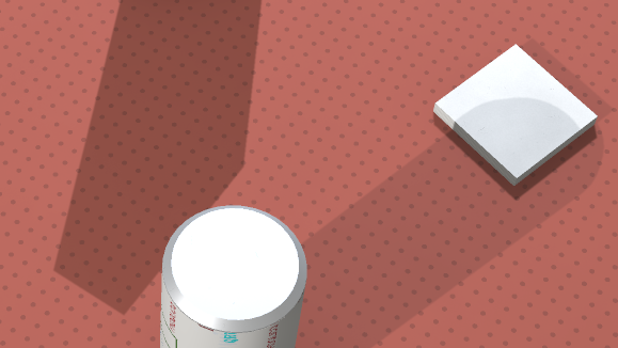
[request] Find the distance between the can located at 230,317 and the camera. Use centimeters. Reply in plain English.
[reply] It's roughly 81.5 centimeters from the lens.
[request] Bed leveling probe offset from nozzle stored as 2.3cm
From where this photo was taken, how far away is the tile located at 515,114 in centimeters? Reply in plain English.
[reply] 102.4 centimeters from the camera.
